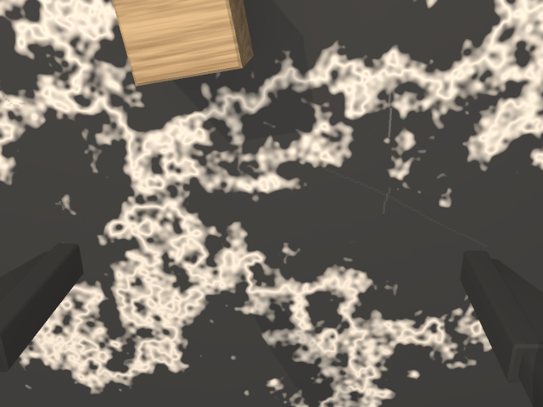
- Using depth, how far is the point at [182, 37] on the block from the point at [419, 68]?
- A string stretched from the point at [182, 37] on the block to the point at [419, 68] would measure 75 mm.
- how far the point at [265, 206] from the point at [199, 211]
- The 3D distance between the point at [265, 206] and the point at [199, 211] comes to 24 mm.
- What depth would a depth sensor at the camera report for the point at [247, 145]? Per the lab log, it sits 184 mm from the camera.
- In camera coordinates, the point at [247, 145] has a depth of 184 mm.
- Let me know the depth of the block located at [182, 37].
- The distance between the lens and the block located at [182, 37] is 144 mm.
